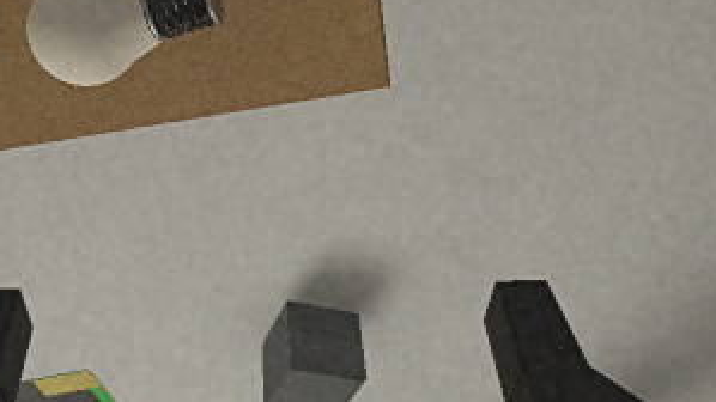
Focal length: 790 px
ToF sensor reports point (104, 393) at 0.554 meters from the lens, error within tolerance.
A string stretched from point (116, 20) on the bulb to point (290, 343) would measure 0.316 meters.
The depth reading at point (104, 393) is 0.554 meters.
